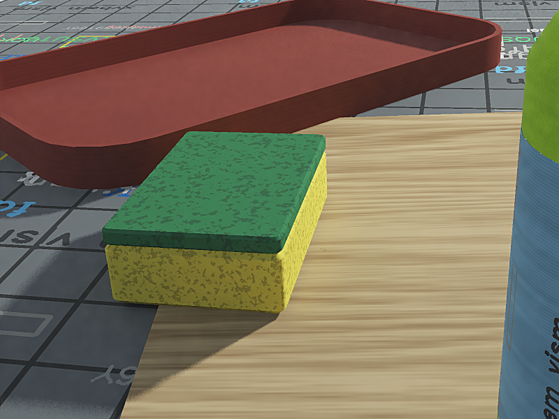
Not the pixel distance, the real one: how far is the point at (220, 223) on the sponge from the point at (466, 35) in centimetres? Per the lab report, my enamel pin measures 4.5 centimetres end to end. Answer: 34.6
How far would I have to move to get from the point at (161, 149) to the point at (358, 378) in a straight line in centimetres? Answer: 17.4
